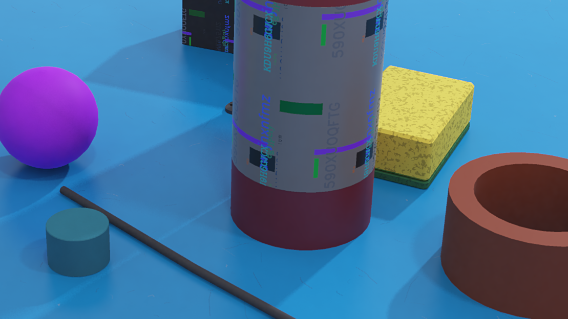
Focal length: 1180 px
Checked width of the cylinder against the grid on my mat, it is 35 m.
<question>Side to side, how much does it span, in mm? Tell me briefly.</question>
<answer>That 35 m doesn't fit this picture. I'd estimate 35 mm.</answer>
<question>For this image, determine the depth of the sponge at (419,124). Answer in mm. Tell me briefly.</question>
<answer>Around 771 mm.</answer>
